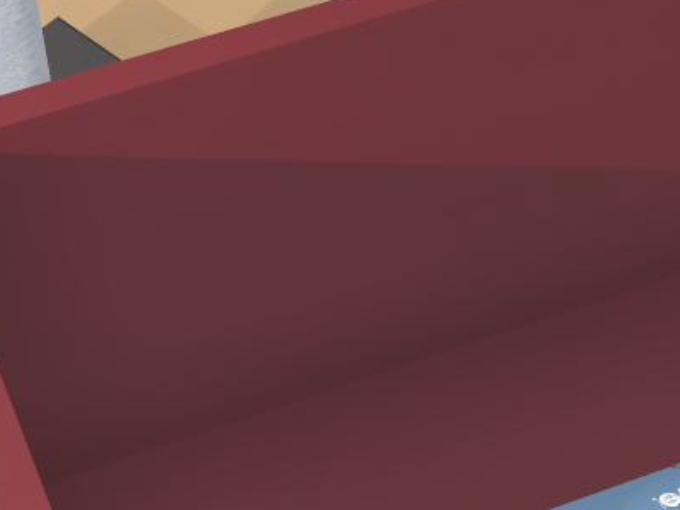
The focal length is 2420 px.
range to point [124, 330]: 52cm
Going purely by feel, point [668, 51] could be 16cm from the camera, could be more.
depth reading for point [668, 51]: 51cm
